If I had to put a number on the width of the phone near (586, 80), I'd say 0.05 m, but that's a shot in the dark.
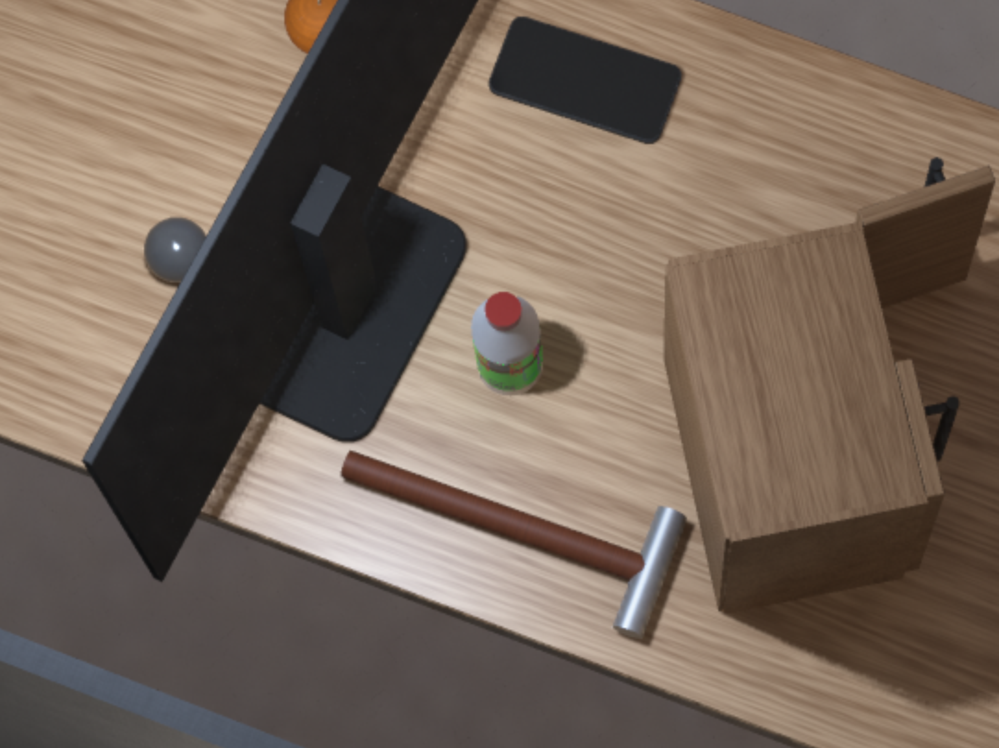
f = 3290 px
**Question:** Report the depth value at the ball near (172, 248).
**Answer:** Roughly 2.81 m.

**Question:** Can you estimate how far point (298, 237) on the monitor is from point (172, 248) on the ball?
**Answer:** Roughly 0.24 m.

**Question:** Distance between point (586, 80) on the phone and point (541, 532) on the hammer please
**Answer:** Roughly 0.42 m.

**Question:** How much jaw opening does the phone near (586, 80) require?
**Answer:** Roughly 0.08 m.

